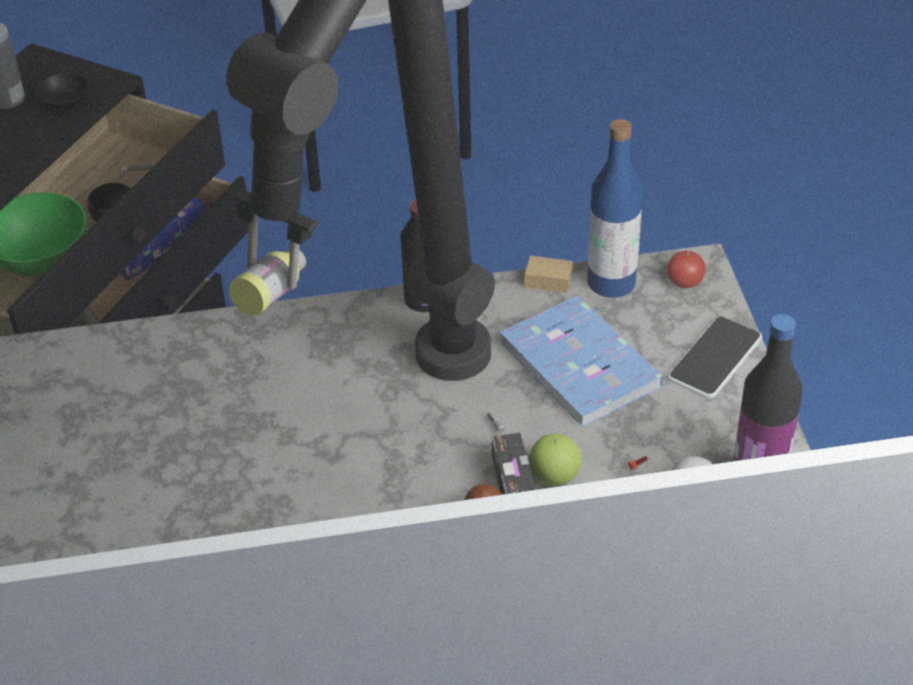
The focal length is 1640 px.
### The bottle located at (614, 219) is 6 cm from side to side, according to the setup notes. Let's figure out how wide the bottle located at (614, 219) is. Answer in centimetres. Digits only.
6

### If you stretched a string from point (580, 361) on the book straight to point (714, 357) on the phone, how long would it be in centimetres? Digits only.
16

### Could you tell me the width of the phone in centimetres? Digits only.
6

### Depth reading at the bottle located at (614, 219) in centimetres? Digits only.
199

